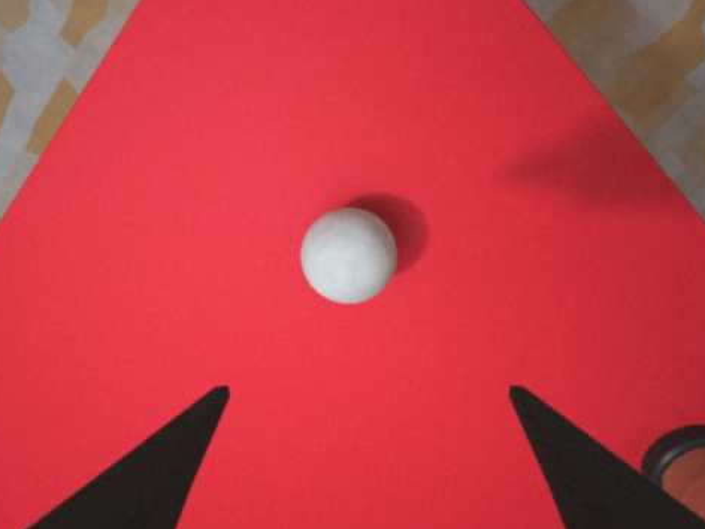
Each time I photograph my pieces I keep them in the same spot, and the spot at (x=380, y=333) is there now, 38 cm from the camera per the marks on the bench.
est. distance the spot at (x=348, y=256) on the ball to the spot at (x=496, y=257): 14 cm
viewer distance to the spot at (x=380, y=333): 38 cm
